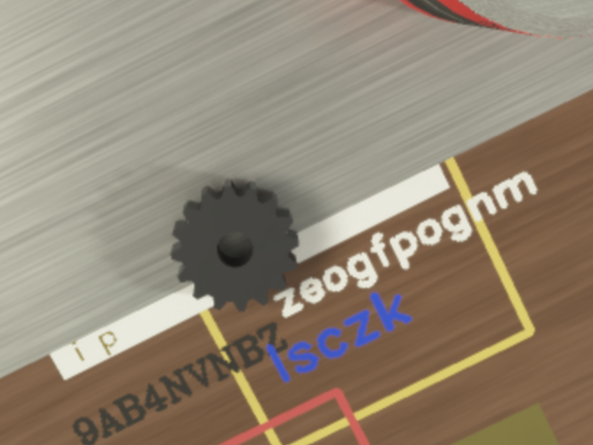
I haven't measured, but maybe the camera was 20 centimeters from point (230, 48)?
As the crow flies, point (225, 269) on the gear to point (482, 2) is 13.4 centimeters.
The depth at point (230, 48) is 34.6 centimeters.
